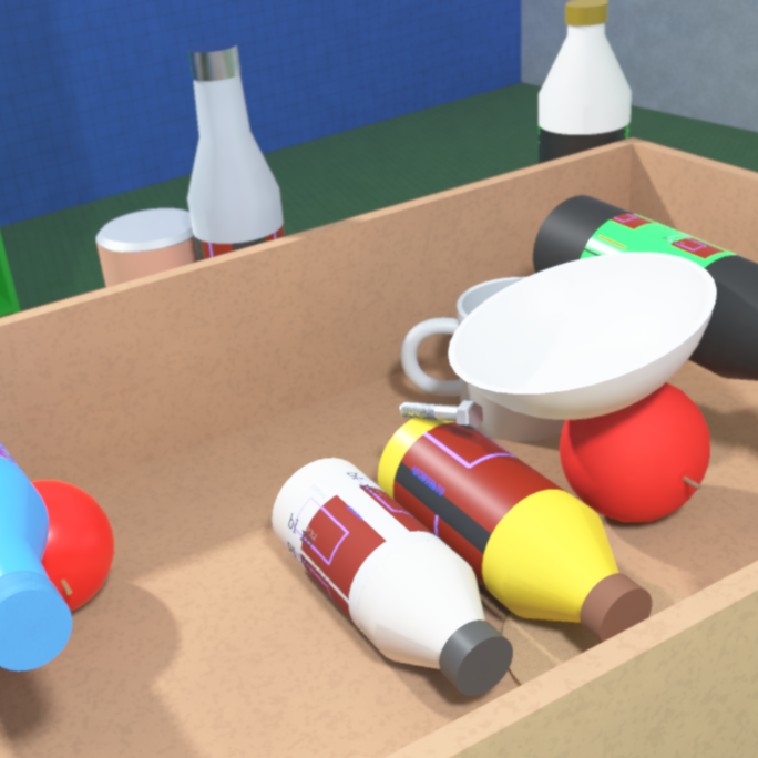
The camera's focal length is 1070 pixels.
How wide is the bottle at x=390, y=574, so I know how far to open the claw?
5.4 cm
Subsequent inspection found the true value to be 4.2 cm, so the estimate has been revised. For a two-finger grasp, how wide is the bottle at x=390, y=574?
4.2 cm
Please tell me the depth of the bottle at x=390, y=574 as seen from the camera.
37.5 cm
